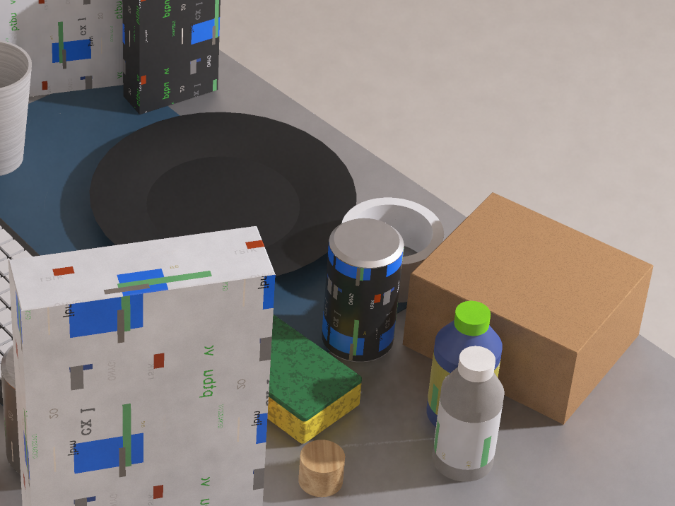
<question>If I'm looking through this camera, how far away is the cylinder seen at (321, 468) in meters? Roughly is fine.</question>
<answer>Roughly 1.7 m from the viewpoint.</answer>
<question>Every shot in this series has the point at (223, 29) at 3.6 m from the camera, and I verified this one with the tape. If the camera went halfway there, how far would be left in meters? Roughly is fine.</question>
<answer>Going by the figure you gave, it's 1.8 m.</answer>
